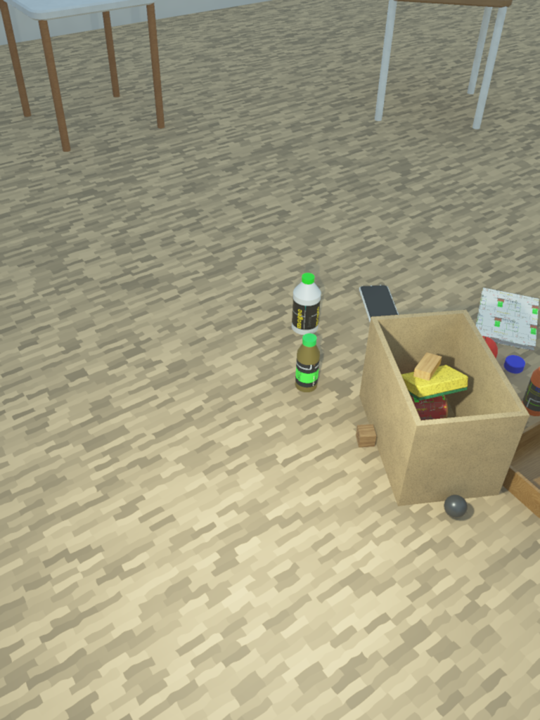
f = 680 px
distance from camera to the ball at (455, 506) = 1.24 metres
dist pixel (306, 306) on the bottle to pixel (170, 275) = 0.44 metres
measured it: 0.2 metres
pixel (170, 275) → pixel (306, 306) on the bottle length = 0.2 metres
